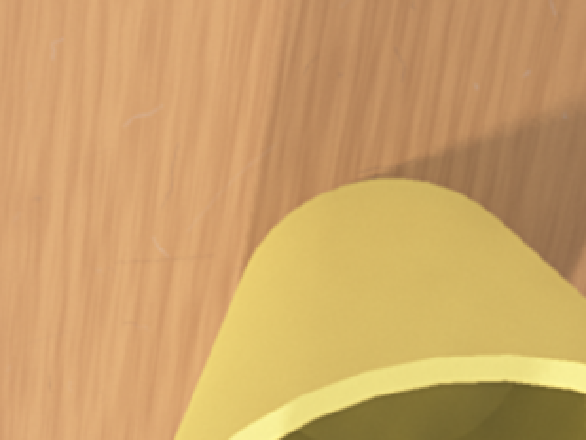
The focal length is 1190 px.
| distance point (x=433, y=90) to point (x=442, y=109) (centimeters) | 0.4 |
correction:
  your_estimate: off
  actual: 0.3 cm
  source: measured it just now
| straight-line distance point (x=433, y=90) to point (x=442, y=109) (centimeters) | 0.3 |
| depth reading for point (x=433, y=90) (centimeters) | 16 |
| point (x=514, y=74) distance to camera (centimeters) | 16 |
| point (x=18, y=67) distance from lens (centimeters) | 15.8 |
